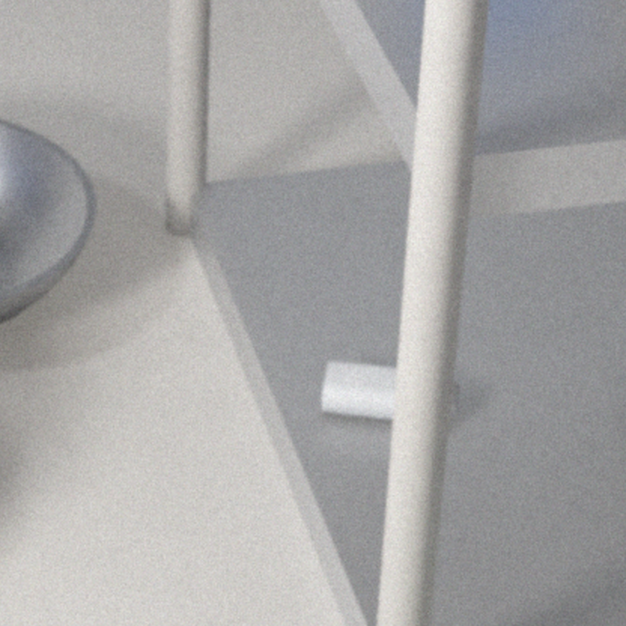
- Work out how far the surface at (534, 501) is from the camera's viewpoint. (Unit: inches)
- 29.4 in
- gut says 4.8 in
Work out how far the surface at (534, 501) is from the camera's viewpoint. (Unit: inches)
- 29.4 in
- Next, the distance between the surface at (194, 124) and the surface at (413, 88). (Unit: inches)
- 9.7 in
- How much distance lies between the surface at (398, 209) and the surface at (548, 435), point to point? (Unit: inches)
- 4.8 in
